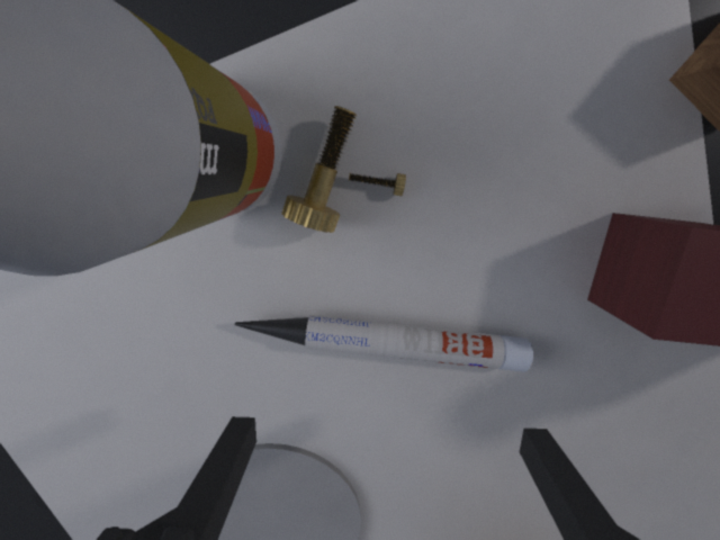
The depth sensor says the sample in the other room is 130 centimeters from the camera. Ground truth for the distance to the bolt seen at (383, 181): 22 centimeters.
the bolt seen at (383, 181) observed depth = 22 centimeters
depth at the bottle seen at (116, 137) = 8 centimeters
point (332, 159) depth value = 20 centimeters
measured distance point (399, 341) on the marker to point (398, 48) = 17 centimeters
